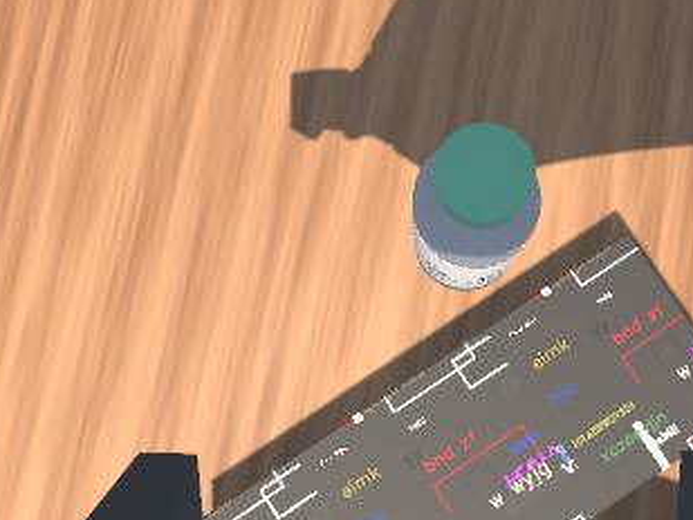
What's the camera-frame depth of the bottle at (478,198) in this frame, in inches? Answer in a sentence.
The range from the camera to the bottle at (478,198) is 10.6 inches.
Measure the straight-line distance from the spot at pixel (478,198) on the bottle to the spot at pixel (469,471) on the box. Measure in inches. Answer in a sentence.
The 3D distance between the spot at pixel (478,198) on the bottle and the spot at pixel (469,471) on the box comes to 5.4 inches.
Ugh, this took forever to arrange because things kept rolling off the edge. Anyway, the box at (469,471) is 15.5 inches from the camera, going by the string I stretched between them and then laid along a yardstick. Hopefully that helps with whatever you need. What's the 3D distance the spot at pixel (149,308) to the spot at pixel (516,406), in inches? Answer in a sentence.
A straight line from the spot at pixel (149,308) to the spot at pixel (516,406) would be 7.2 inches long.
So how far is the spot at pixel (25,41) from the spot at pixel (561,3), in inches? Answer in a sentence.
Going straight from the spot at pixel (25,41) to the spot at pixel (561,3) covers 10.5 inches.
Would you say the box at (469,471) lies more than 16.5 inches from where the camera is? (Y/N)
N
